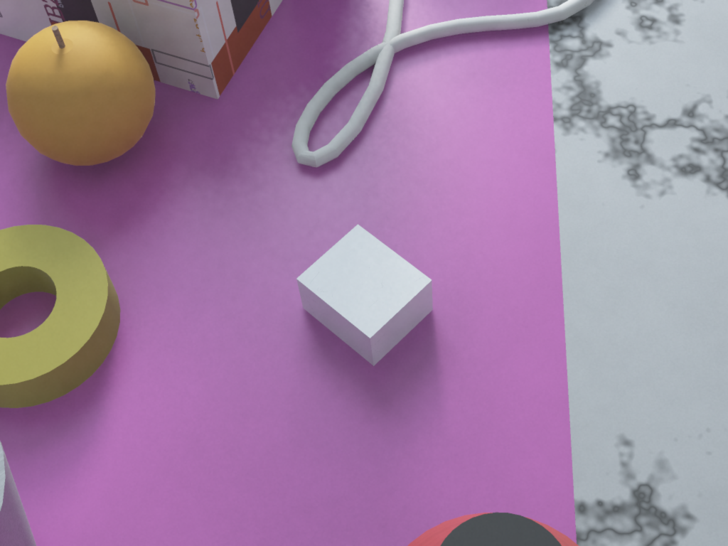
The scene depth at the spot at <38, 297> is 45.2 centimeters.
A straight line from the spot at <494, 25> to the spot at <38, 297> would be 23.2 centimeters long.
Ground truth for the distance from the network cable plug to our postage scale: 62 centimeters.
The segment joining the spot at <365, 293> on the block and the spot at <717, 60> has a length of 20 centimeters.
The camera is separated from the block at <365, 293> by 41.7 centimeters.
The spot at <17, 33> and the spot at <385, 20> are 17.2 centimeters apart.
